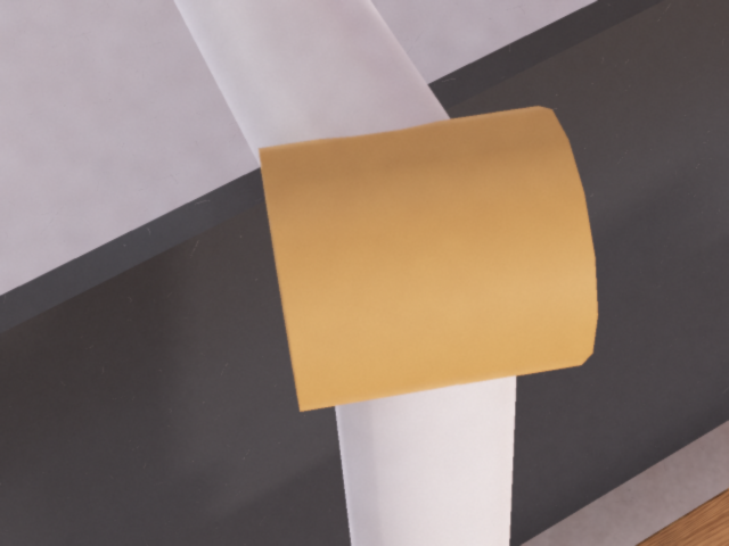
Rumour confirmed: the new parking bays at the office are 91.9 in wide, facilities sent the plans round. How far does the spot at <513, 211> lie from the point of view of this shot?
15.6 in
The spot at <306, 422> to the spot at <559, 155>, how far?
24.1 in
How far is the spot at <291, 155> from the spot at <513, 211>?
2.8 in
